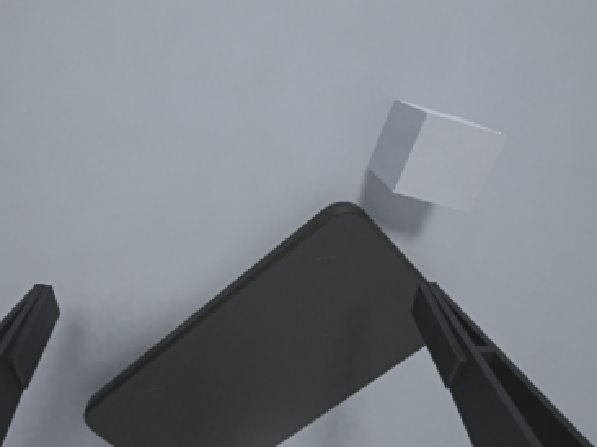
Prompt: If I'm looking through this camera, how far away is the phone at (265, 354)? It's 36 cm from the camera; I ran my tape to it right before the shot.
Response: It's 36 cm, as stated.

